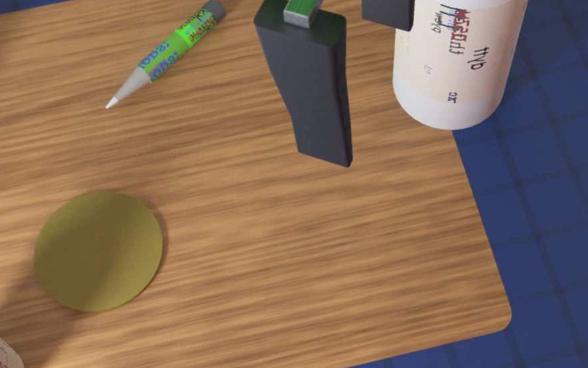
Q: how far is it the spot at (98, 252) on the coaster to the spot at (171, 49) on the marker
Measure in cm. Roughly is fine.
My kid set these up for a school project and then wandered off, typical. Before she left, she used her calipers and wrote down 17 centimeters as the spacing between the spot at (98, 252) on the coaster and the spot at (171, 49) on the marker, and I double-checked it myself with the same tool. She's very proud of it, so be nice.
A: I get 17 centimeters.
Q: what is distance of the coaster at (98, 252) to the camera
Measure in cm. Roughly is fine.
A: Depth: 71 centimeters.
